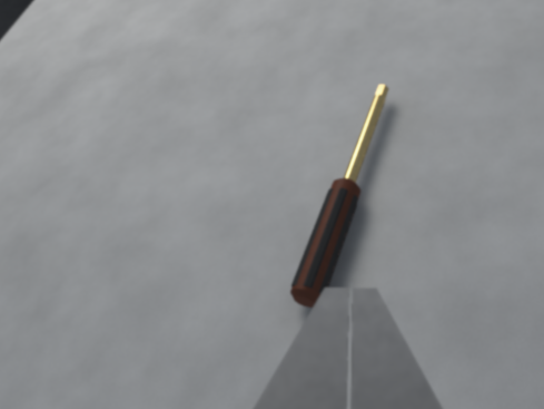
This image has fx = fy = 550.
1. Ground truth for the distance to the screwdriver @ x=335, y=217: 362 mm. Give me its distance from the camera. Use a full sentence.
The screwdriver @ x=335, y=217 is at a depth of 362 mm.
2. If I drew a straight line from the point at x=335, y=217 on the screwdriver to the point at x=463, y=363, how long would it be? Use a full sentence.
The vector from the point at x=335, y=217 on the screwdriver to the point at x=463, y=363 has a length of 125 mm.
